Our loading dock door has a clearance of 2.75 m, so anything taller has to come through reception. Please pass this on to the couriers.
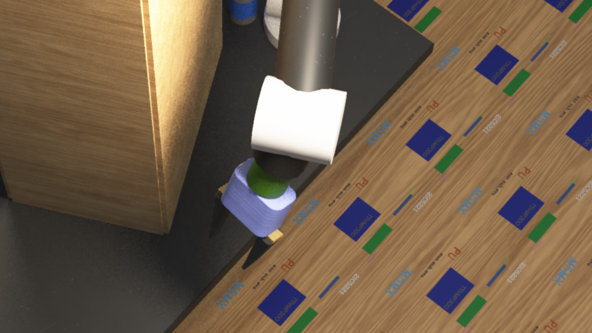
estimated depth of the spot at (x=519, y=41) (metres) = 3.09
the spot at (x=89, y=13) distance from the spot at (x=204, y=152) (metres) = 0.6
